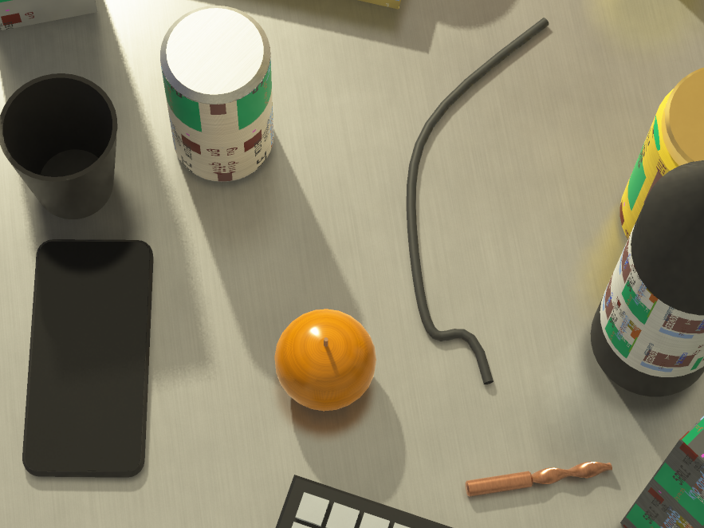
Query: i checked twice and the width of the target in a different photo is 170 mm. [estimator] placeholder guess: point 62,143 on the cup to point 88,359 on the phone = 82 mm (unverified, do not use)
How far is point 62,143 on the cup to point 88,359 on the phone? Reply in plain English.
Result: A straight line from point 62,143 on the cup to point 88,359 on the phone would be 148 mm long.
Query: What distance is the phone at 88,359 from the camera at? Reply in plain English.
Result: Measured from the camera, the phone at 88,359 is 1110 mm away.
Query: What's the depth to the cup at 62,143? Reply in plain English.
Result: The cup at 62,143 is at a depth of 1157 mm.
